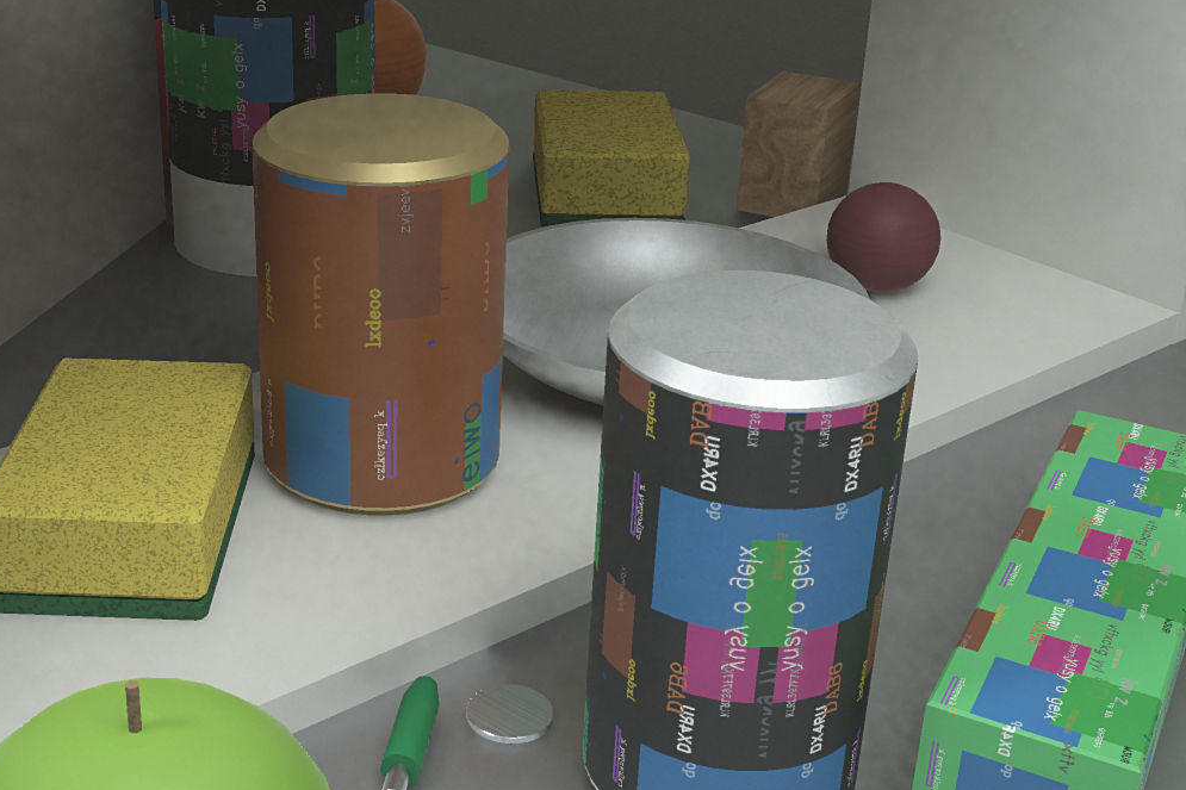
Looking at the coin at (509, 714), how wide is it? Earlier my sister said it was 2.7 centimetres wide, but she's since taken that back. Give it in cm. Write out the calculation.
Distance from the camera ≈ 42.8 cm
Opposite edges: (466, 713), (552, 713)
Span in pixels = 552 - 466 = 86 px
Focal length ≈ 1670 px
True span = distance from the camera · span in pixels / focal length = 42.8 · 86 / 1670 = 2.2 cm
